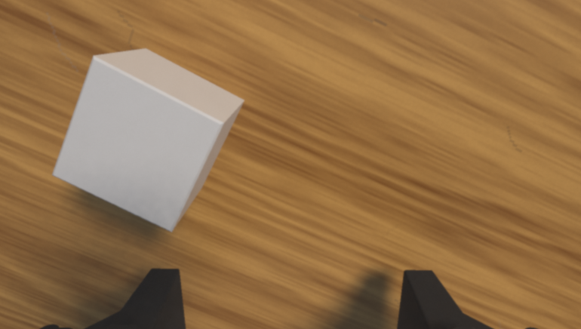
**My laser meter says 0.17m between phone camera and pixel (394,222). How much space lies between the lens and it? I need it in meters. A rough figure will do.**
0.17m

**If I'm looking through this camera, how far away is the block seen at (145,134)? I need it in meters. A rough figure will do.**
about 0.12m

